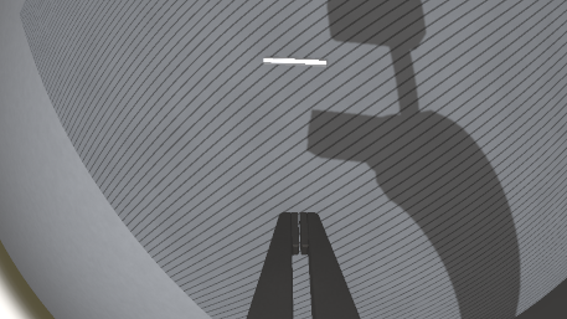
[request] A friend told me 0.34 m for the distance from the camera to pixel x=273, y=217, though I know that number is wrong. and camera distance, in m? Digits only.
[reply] 0.232
